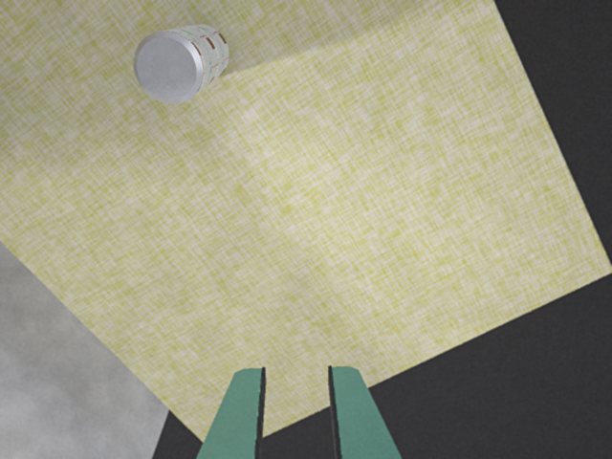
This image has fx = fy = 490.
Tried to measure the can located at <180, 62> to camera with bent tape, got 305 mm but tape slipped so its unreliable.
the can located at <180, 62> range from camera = 366 mm
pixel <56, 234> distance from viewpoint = 578 mm
